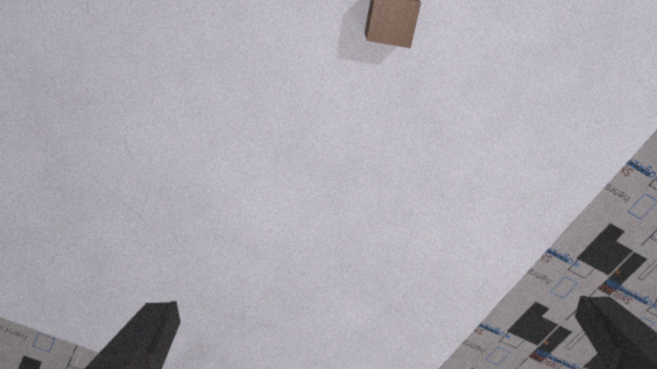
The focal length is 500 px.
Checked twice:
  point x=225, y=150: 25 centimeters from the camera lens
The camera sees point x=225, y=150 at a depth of 25 centimeters.
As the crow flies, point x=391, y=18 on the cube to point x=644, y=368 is 15.8 centimeters.
